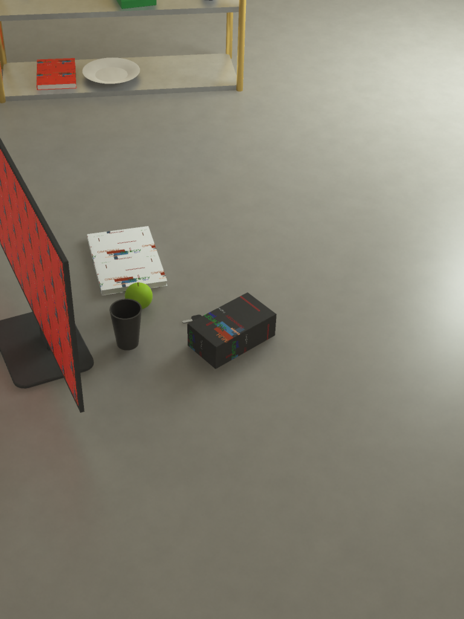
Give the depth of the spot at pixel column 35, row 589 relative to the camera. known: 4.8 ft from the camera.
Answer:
4.8 ft.
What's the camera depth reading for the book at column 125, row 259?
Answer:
6.8 ft.
